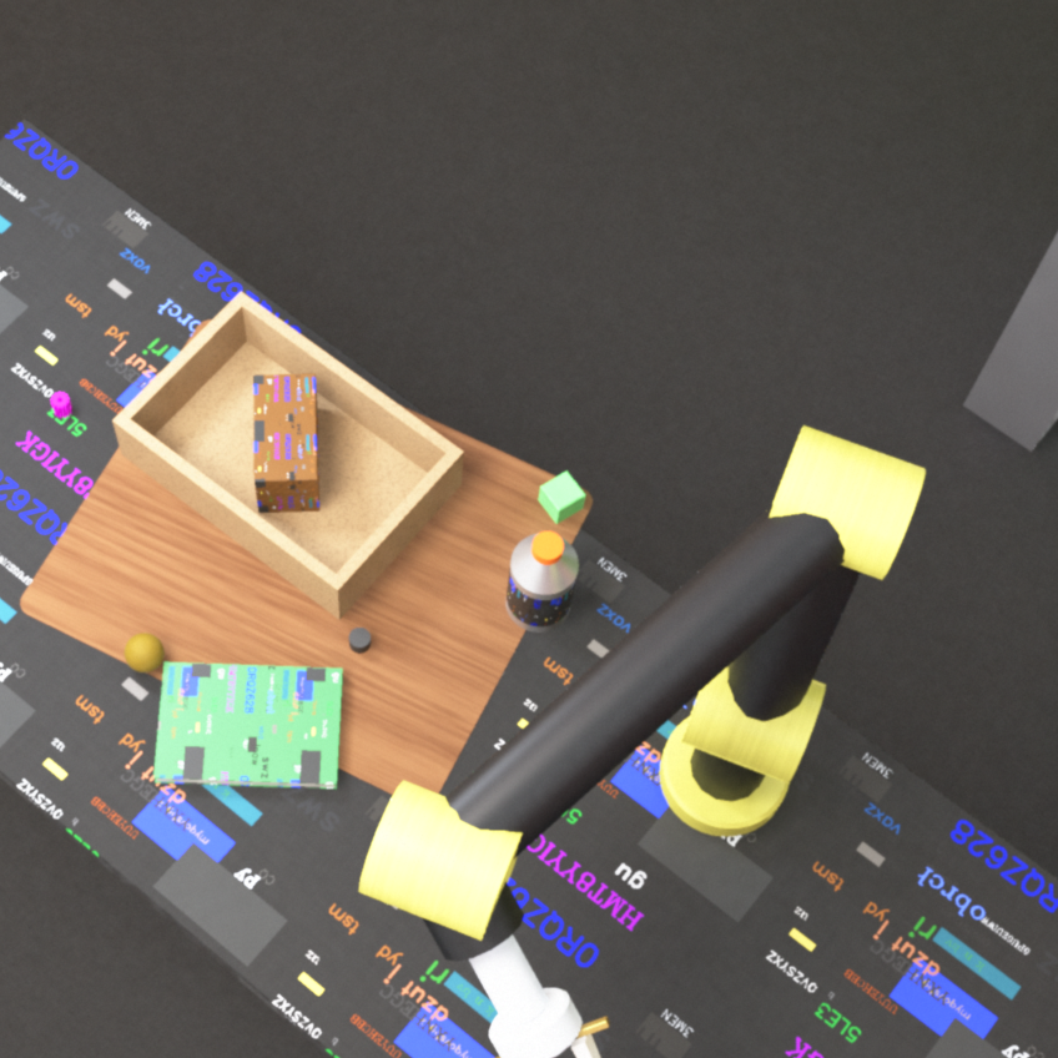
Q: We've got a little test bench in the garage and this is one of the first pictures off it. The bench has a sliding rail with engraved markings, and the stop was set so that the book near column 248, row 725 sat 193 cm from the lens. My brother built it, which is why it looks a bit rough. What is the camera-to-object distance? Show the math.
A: Distance = 193.0 cm (as stated)
There's nothing to calculate: the depth is 193.0 cm.
